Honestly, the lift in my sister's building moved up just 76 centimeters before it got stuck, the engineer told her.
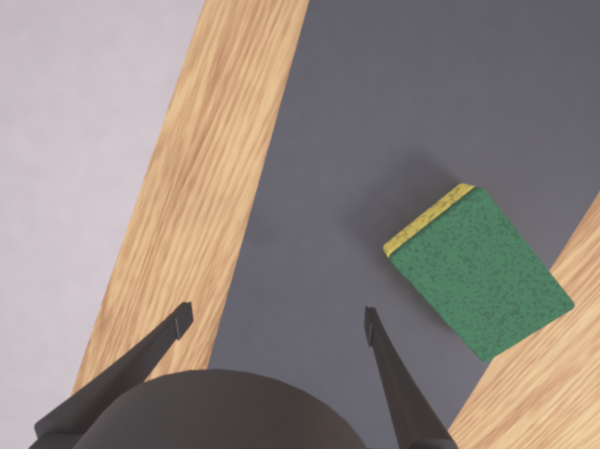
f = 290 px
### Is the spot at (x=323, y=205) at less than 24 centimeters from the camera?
Yes.

